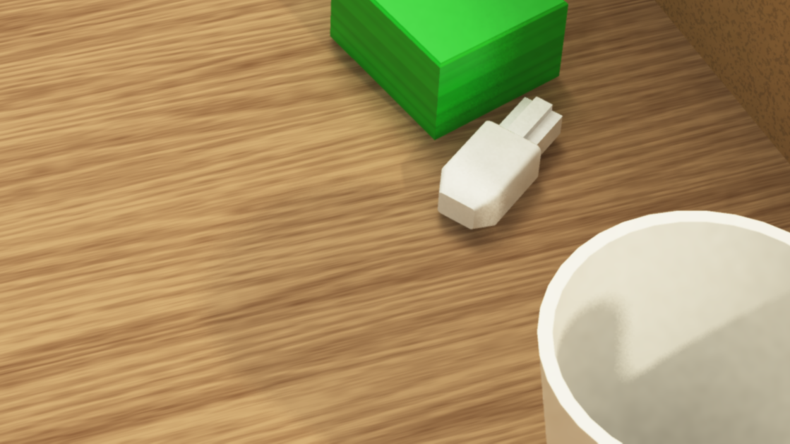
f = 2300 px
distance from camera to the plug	0.583 m
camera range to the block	0.594 m
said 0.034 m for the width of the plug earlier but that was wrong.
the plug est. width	0.019 m
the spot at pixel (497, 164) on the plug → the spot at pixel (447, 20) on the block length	0.041 m
